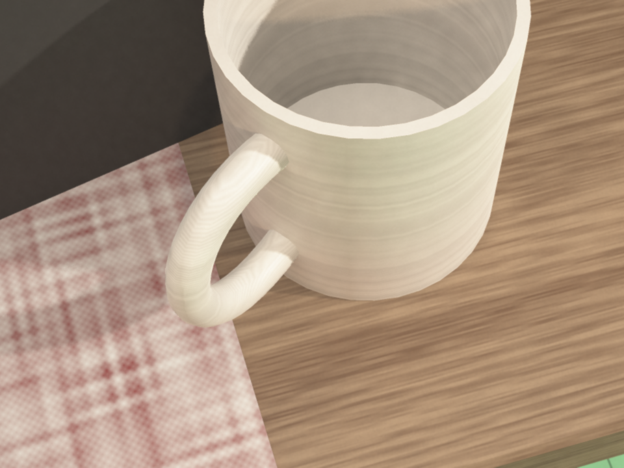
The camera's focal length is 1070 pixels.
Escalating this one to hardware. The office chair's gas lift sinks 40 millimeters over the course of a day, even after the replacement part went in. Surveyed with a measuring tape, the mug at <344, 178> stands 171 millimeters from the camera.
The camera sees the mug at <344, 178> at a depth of 171 millimeters.
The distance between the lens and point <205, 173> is 226 millimeters.
